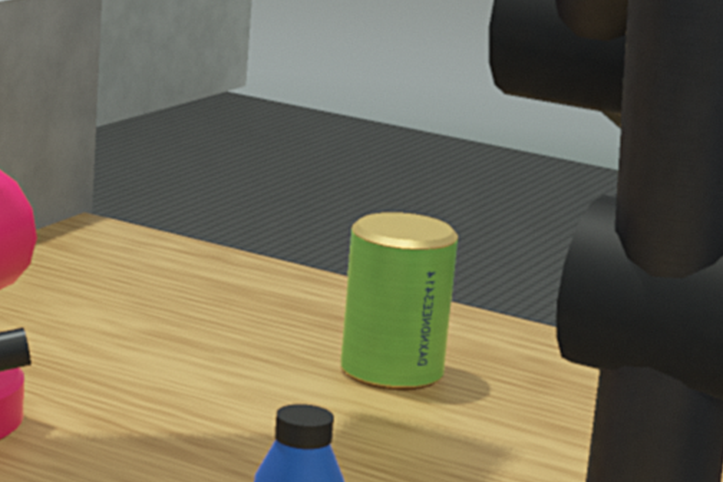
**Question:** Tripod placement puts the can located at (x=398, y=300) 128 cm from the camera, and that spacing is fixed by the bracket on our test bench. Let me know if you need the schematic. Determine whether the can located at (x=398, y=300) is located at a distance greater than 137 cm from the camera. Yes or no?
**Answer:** No

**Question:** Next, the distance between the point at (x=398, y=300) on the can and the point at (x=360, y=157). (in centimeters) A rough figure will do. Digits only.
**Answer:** 397

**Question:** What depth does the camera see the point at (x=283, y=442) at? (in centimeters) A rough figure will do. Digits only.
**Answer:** 95

